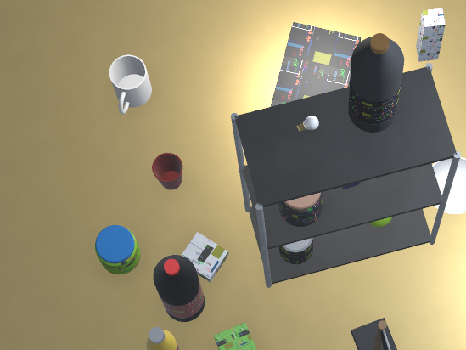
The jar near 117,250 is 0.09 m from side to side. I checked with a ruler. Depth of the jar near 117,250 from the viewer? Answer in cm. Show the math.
Actual size: about 9.0 cm (from the question)
Edge pixels: (99, 259), (135, 240)
Size in pixels = sqrt((135 - 99)^2 + (259 - 240)^2) = 41 px
Focal length: about 1470 px
Distance = focal length * actual size / size in pixels = 1470 * 9.0 / 41 = 322.7 cm
